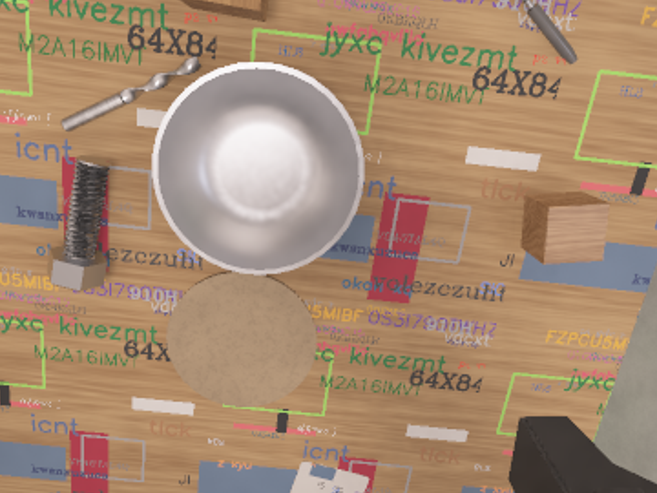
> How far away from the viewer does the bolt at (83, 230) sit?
316 mm
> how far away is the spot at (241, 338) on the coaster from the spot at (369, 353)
89 mm
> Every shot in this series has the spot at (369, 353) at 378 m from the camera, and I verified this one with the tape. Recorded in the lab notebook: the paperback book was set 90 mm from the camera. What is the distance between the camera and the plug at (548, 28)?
316 mm
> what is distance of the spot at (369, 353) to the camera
378 m can't be right. It looks like about 378 mm.
